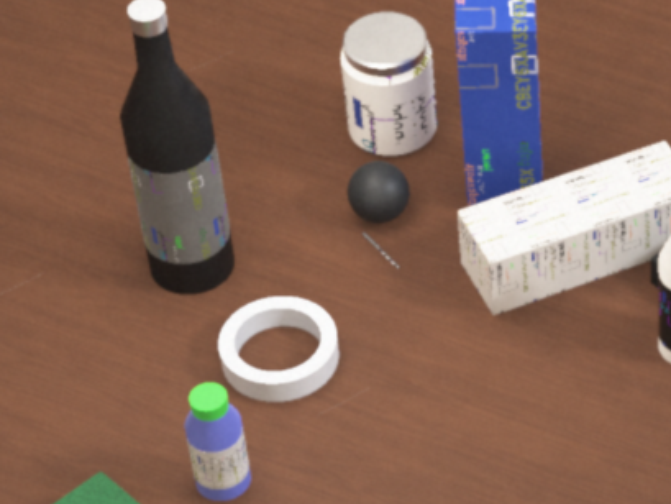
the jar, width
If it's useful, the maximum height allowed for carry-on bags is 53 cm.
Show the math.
Depth: about 248.0 cm
Edge pixels: (345, 88), (432, 79)
Size in the image = sqrt((432 - 345)^2 + (88 - 79)^2) = 87 px
Focal length: about 2700 px
Real size = depth * size in the image / focal length = 248.0 * 87 / 2700 = 8.0 cm
